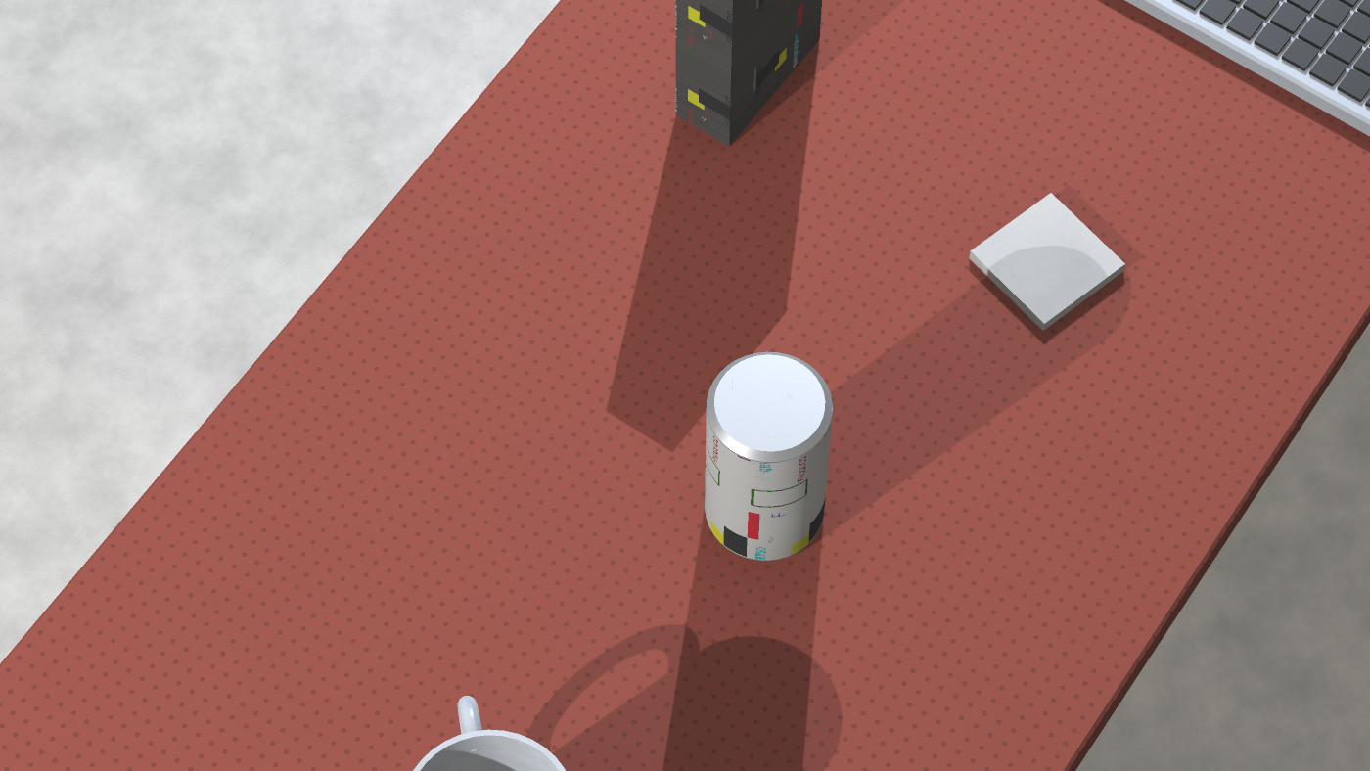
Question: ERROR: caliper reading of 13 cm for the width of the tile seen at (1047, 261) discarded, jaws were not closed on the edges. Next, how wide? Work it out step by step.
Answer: Distance from the camera ≈ 191.3 cm
Edge pixels: (1009, 223), (1085, 298)
Size in pixels = √((1085 - 1009)² + (298 - 223)²) = 107 px
Focal length ≈ 3330 px
Physical size = distance from the camera · size in pixels / focal length = 191.3 · 107 / 3330 = 6.1 cm
